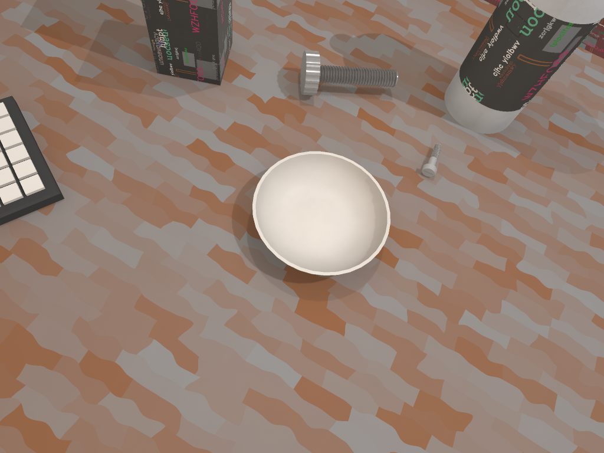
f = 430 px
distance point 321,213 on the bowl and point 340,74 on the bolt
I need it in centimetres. 16.8
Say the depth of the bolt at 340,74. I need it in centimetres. 48.5
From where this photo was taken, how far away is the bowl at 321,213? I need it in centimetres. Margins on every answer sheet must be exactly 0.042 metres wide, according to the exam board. 43.3
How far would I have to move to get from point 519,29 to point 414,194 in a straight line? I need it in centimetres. 18.3
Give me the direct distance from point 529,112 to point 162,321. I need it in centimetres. 49.8
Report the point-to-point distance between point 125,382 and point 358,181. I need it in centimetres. 27.9
